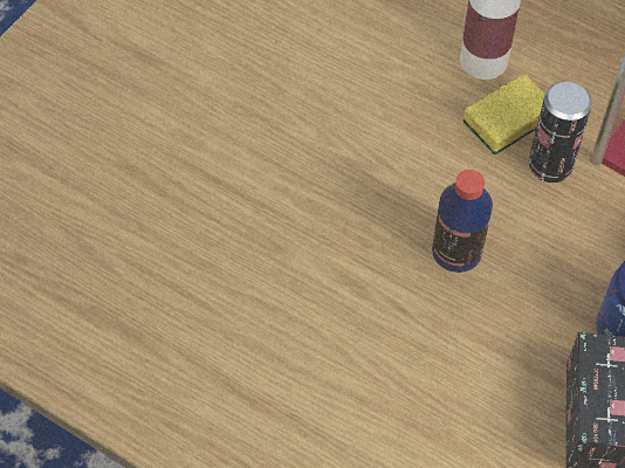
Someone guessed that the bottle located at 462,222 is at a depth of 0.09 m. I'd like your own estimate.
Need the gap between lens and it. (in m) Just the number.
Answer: 1.42
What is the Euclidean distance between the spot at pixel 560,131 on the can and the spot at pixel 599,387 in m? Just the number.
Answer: 0.3
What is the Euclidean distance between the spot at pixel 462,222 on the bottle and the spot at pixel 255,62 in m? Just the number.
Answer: 0.39
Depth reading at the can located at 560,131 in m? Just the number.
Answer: 1.48
